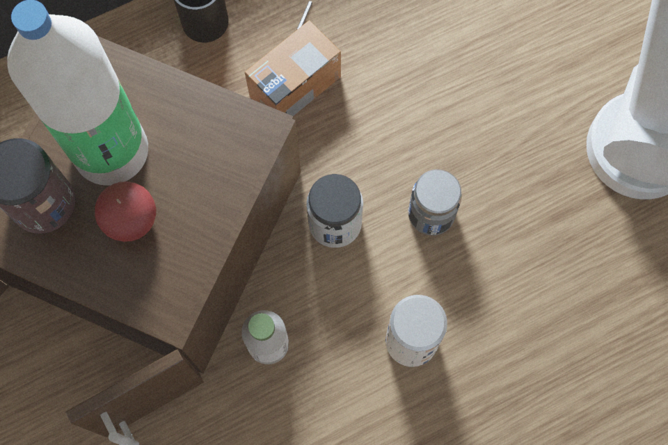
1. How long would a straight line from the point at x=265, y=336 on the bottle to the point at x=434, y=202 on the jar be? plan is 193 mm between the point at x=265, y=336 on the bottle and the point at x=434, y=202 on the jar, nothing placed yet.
265 mm
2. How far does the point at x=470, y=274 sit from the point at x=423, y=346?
183 mm
